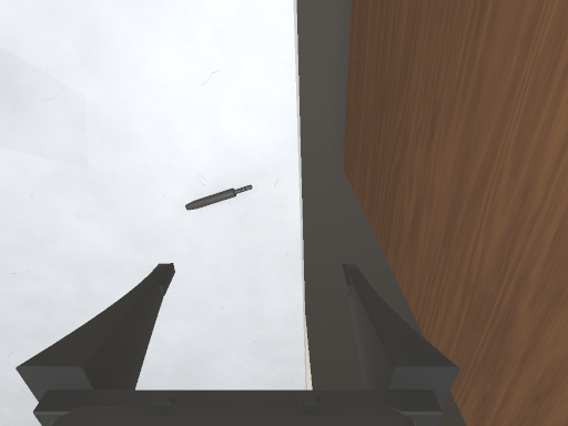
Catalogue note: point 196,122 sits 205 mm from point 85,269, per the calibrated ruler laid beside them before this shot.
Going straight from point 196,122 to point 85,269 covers 205 mm.
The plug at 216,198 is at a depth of 277 mm.
